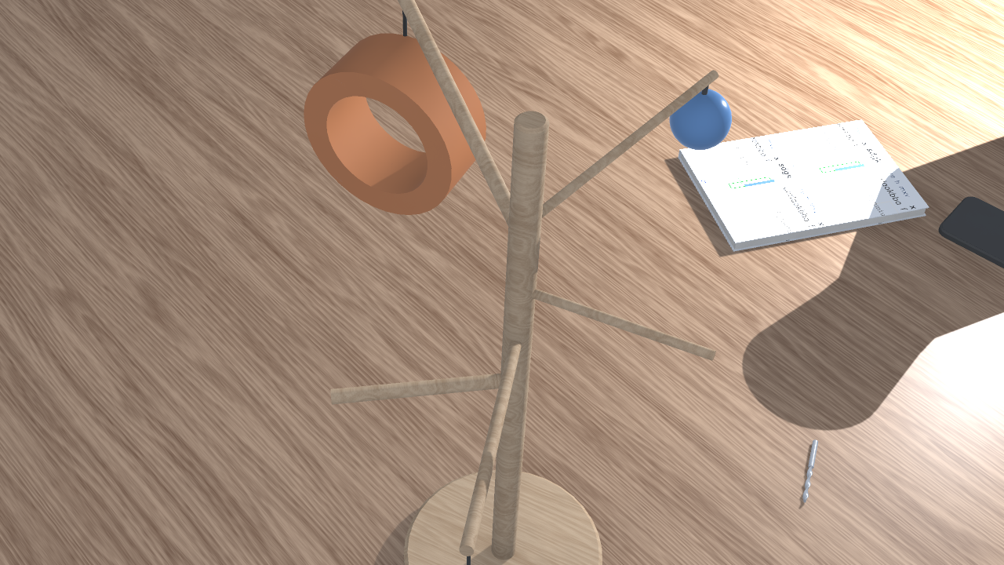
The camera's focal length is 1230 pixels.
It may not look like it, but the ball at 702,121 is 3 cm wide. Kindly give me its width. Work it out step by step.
Physical size = 3.0 cm, as given
Answer: 3.0 cm
